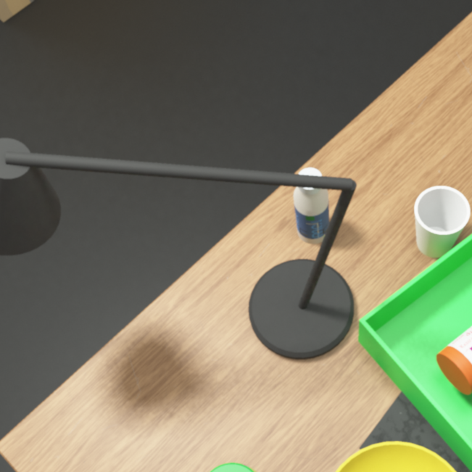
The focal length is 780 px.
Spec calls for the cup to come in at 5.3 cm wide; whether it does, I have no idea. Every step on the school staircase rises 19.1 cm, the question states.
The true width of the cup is 6.8 cm.
